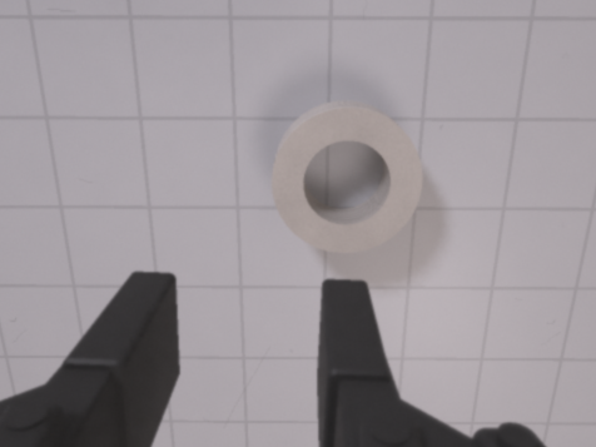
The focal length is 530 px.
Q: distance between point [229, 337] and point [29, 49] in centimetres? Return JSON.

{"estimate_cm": 14.1}

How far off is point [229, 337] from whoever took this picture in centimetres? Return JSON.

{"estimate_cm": 23.9}

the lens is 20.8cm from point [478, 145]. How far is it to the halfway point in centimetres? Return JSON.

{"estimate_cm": 10.4}

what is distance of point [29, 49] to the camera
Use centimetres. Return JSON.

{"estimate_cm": 19.6}

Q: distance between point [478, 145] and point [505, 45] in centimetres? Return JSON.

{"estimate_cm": 3.8}

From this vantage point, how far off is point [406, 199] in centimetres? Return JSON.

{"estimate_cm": 19.6}

